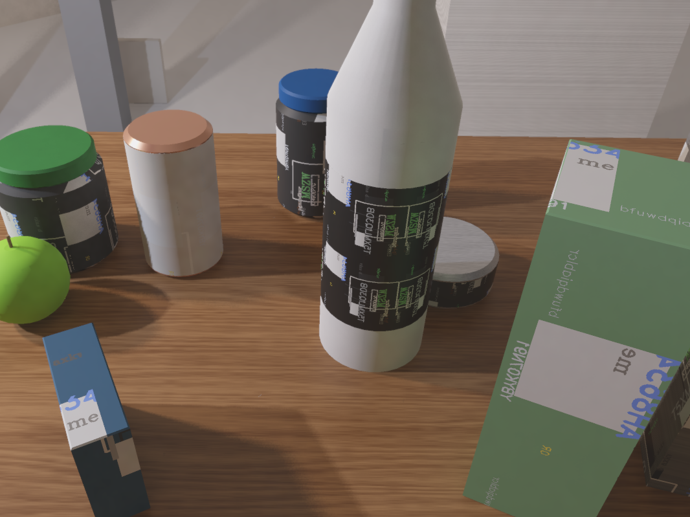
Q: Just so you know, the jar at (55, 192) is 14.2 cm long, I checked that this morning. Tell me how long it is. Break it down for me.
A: Actual size = 14.2 cm (as stated)
There's nothing to calculate: the length is 14.2 cm.
